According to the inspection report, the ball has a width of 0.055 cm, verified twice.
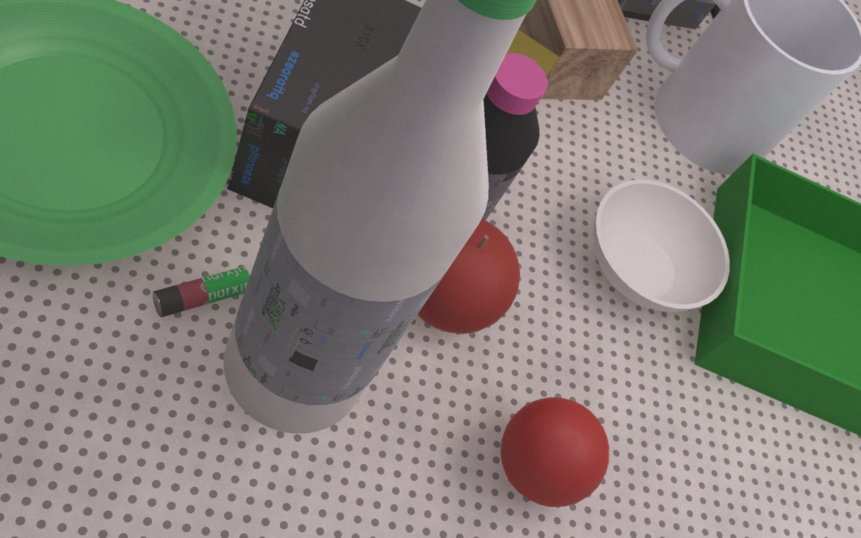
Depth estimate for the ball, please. 0.485 meters
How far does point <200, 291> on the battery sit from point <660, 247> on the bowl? 0.302 meters
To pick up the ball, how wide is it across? It looks closer to 0.055 meters, so I'd double-check that 0.055 cm.
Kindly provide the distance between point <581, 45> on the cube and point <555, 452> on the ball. 0.282 meters
